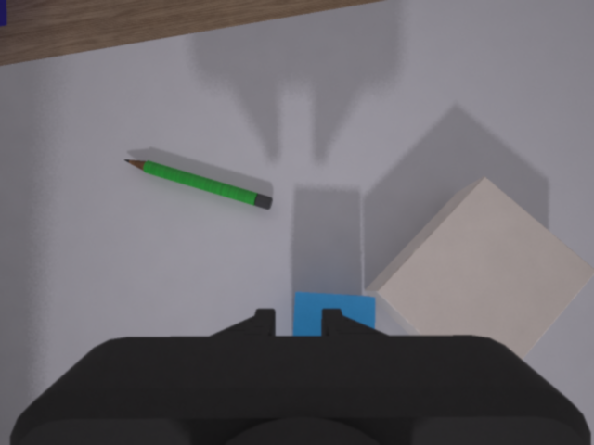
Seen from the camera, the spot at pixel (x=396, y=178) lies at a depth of 23.9 centimetres.
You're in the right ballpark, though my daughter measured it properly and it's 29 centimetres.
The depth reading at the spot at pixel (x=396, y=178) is 29 centimetres.
